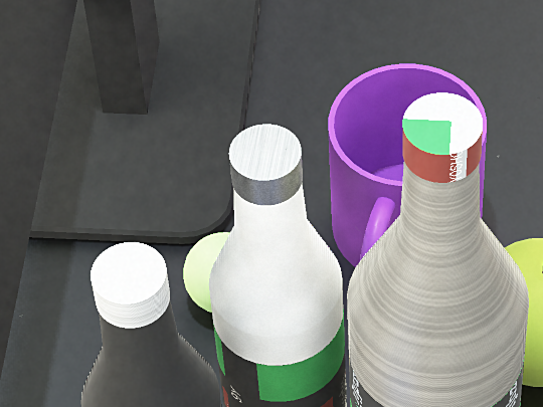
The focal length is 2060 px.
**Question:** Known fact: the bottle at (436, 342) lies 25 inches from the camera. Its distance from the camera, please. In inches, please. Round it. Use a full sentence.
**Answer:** The distance between the lens and the bottle at (436, 342) is 25 inches.

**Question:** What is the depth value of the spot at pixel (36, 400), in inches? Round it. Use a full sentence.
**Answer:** The distance from the camera to the spot at pixel (36, 400) is 32 inches.

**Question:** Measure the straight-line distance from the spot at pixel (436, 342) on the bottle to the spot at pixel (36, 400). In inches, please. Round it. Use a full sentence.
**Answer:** The segment joining the spot at pixel (436, 342) on the bottle and the spot at pixel (36, 400) has a length of 9 inches.

